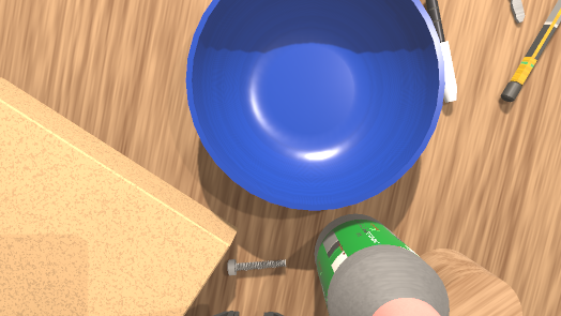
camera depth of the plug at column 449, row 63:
20.7 cm
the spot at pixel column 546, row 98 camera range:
21.8 cm
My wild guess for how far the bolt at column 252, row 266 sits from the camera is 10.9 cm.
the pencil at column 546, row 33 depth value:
20.8 cm
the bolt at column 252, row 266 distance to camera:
21.9 cm
